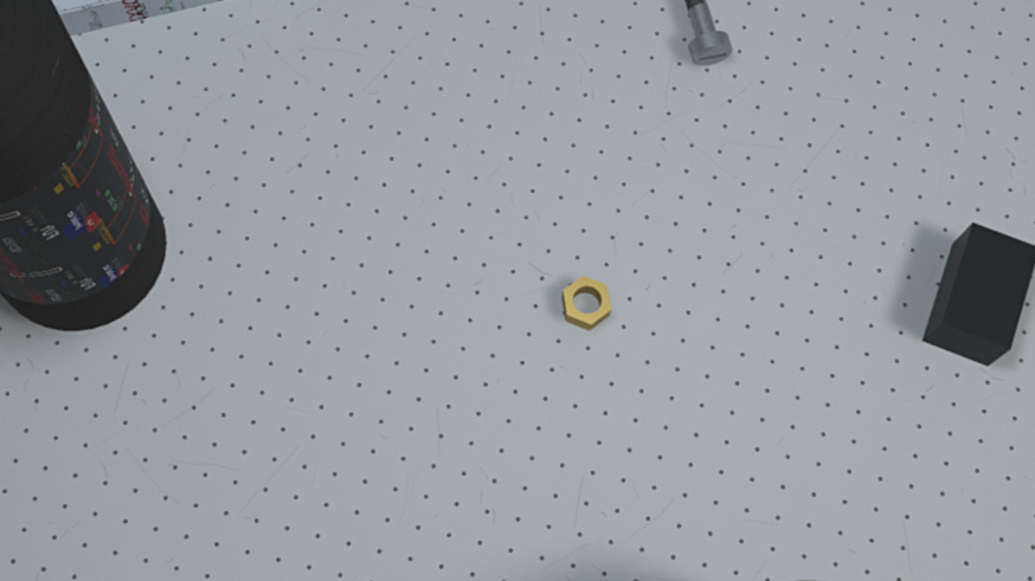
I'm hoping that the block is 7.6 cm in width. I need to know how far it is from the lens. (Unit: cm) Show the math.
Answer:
Physical size ≈ 3.4 cm
Opposite edges: (940, 281), (1022, 307)
Size in the image = sqrt((1022 - 940)^2 + (307 - 281)^2) = 86 px
Focal length ≈ 1480 px
Depth = focal length * physical size / size in the image = 1480 * 3.4 / 86 = 58.5 cm
